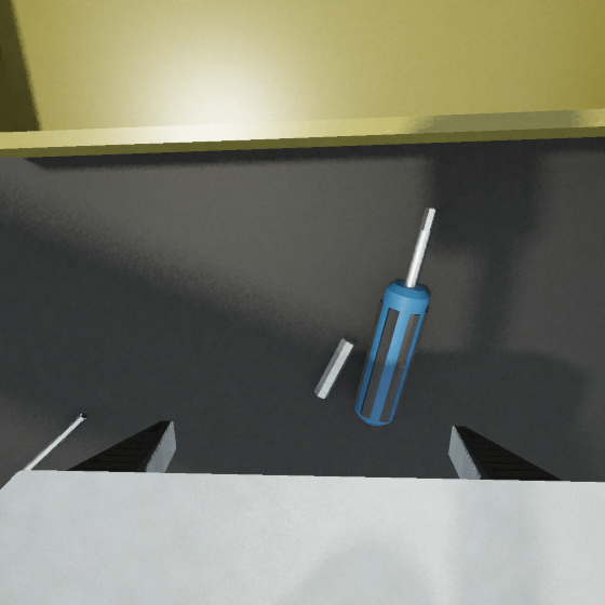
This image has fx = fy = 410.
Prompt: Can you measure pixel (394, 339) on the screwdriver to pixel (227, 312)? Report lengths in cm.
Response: 8.4

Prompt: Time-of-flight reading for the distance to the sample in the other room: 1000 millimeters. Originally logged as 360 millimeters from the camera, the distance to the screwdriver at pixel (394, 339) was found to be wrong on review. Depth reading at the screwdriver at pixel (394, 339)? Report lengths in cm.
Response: 18.5

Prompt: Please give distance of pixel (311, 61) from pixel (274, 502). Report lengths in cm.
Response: 16.2

